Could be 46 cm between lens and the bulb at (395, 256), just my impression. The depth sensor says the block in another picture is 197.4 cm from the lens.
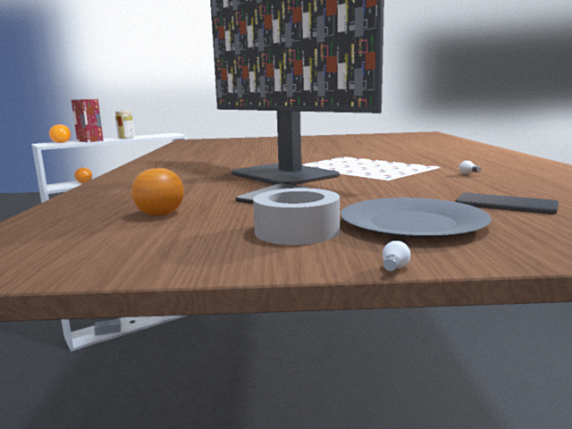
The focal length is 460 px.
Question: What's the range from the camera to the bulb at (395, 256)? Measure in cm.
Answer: 47 cm.

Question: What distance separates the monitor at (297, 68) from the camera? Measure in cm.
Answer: 95.2 cm.

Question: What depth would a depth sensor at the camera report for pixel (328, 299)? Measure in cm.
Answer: 46.3 cm.

